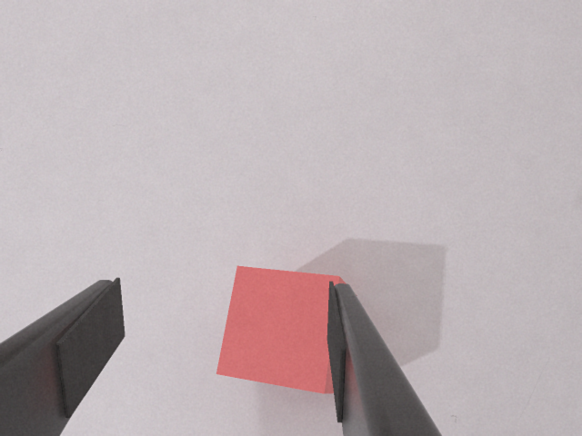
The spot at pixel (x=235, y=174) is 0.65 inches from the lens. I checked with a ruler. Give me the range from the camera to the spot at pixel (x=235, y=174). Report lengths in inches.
It looks closer to 11.9 inches, so I'd double-check that 0.65 inches.

